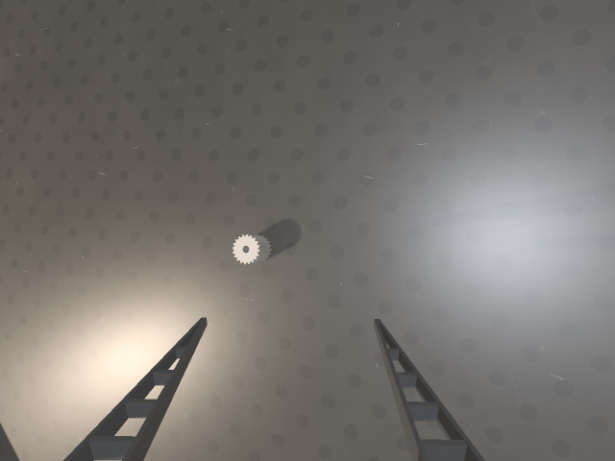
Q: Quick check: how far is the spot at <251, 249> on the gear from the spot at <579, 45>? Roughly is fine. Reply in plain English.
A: ~27 cm
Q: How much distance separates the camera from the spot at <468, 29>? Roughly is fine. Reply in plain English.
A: About 24 cm from the camera.
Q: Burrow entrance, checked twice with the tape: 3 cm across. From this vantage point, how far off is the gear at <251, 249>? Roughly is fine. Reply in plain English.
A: 25 cm or so.
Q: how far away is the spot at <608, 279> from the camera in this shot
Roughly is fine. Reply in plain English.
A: I'd say 21 cm.
